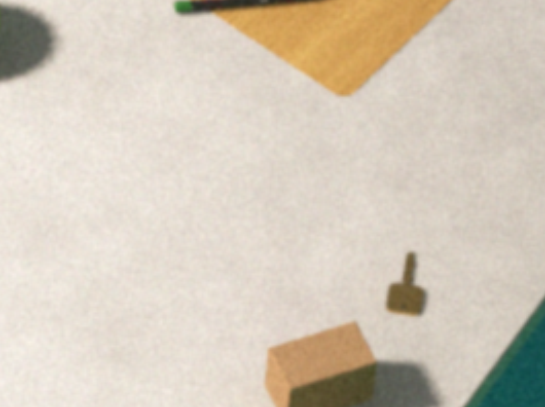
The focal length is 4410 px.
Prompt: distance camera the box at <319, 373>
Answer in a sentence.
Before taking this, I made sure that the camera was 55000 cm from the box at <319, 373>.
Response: About 332 cm, going by the photo. Is 55000 cm a typo?

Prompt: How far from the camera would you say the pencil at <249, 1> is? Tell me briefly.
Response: The pencil at <249, 1> sits about 359 cm away.

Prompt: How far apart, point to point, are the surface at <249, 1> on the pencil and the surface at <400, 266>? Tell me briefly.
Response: About 28 cm apart.

